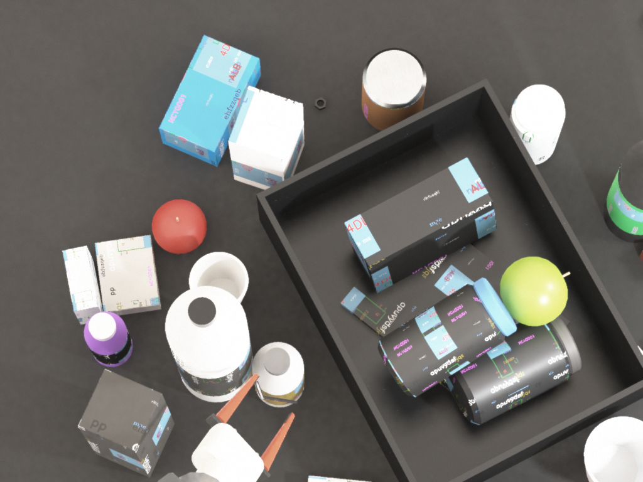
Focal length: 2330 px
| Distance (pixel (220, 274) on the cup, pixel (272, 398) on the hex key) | 1 ft |
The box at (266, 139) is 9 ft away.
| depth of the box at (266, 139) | 9 ft |
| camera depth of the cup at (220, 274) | 9 ft |
